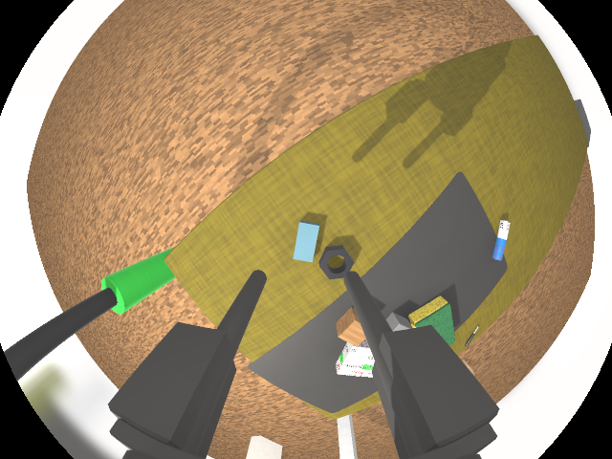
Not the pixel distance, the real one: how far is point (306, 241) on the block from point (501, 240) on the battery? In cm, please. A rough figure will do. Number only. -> 34
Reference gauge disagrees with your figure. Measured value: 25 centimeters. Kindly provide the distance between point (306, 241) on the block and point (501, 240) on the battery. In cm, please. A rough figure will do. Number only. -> 25
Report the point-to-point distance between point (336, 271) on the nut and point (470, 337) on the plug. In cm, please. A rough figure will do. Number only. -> 26
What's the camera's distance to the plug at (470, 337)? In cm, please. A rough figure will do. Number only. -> 21
